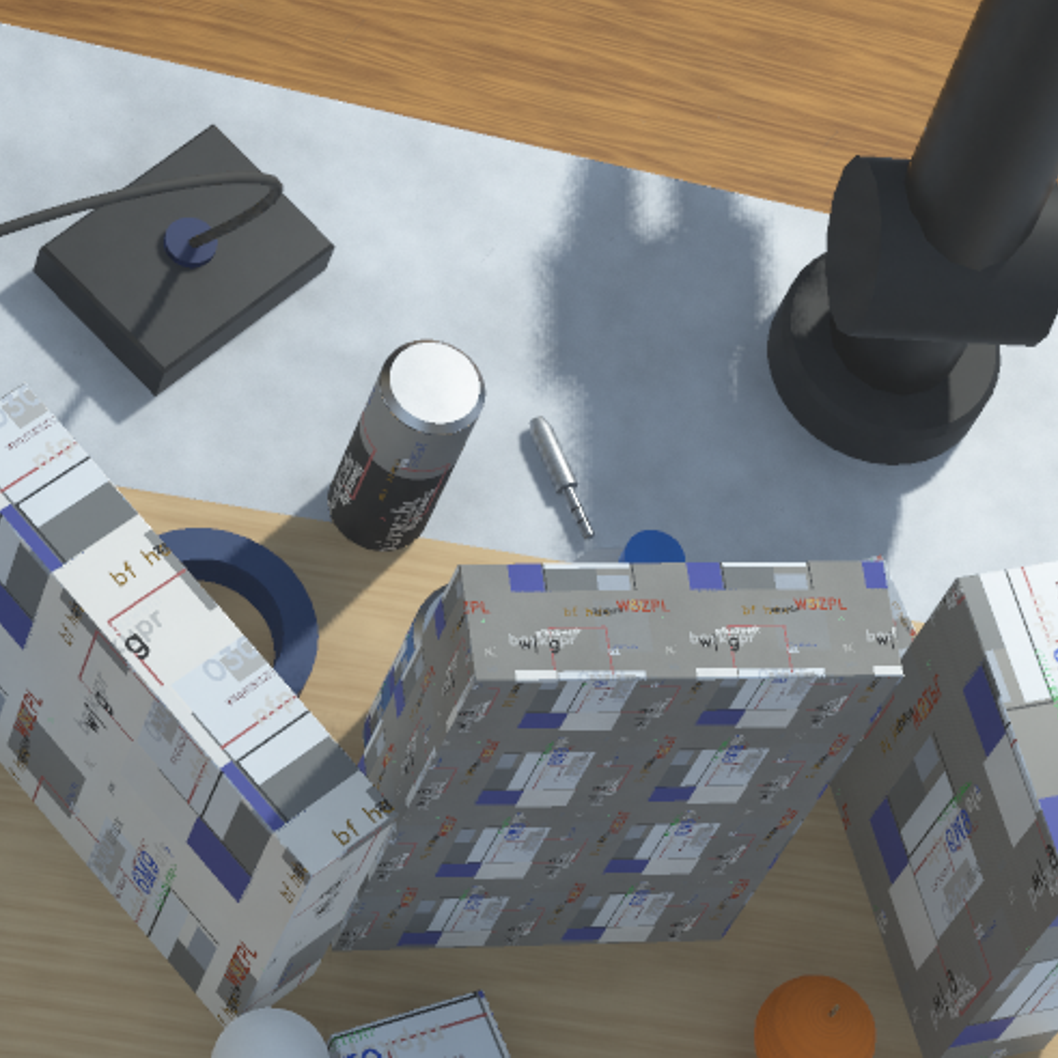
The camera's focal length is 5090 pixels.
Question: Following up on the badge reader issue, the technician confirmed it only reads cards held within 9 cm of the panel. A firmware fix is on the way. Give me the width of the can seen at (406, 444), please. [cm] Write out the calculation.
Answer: Depth ≈ 251.1 cm
Opposite edges: (358, 423), (453, 468)
Span in the image = sqrt((453 - 358)^2 + (468 - 423)^2) = 105 px
Actual span = depth * span in the image / focal length = 251.1 * 105 / 5090 = 5.2 cm
